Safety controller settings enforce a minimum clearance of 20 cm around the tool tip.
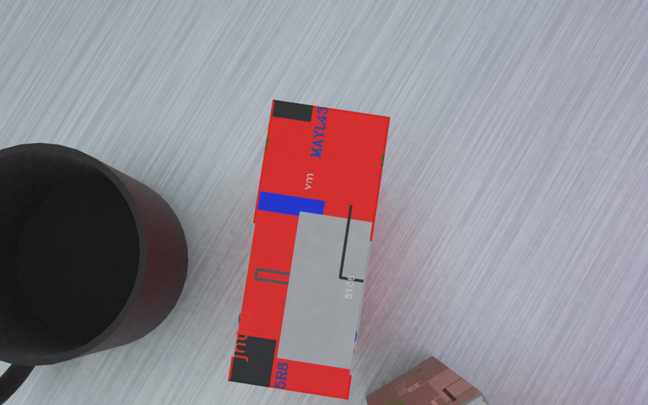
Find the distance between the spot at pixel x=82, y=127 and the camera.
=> 49.3 cm
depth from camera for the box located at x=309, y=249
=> 30.7 cm
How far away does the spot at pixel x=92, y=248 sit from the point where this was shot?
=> 48.4 cm
